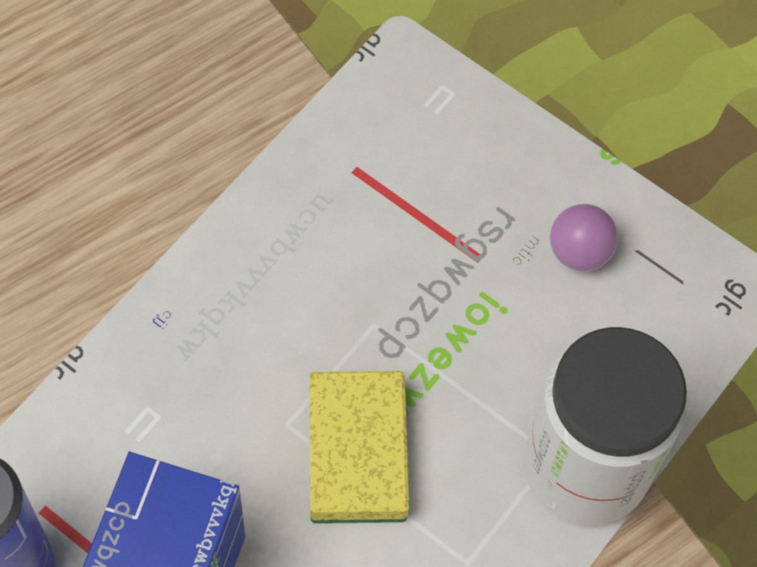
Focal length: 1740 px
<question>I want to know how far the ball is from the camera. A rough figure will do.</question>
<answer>107 cm</answer>
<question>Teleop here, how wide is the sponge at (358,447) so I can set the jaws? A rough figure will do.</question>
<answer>6 cm</answer>
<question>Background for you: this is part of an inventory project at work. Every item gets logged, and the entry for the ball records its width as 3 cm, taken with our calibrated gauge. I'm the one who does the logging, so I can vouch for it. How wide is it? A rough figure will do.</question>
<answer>3 cm</answer>
